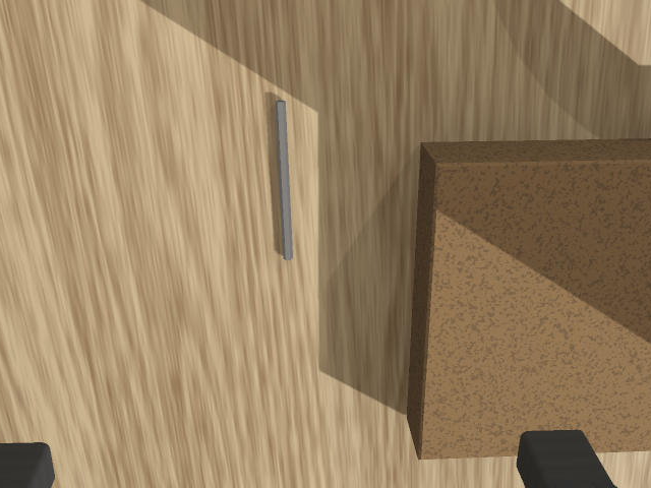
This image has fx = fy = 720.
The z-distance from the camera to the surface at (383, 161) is 22.2 cm.
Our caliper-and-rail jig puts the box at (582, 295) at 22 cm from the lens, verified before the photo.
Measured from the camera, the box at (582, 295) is 22 cm away.
